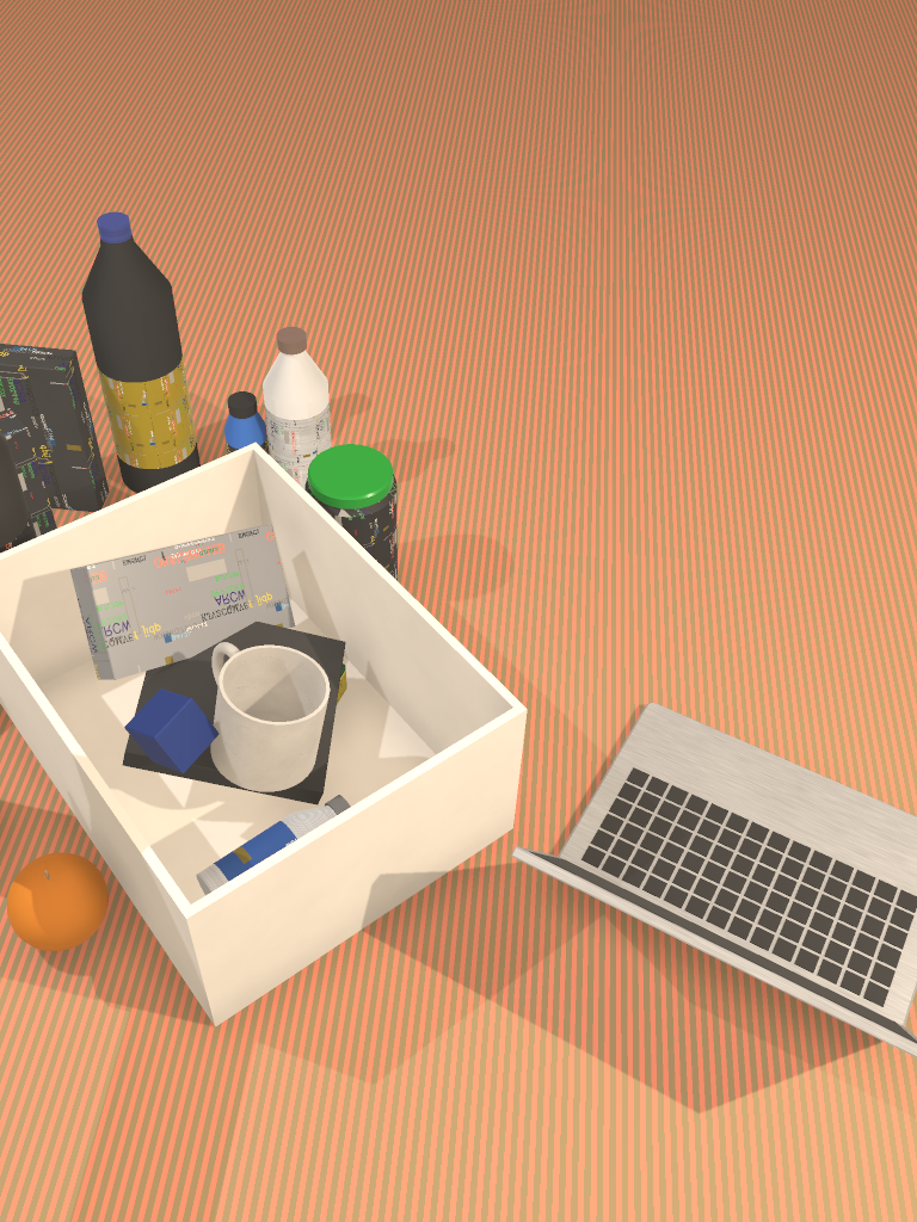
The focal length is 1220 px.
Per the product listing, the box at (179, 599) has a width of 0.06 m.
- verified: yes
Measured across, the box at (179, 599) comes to 0.06 m.
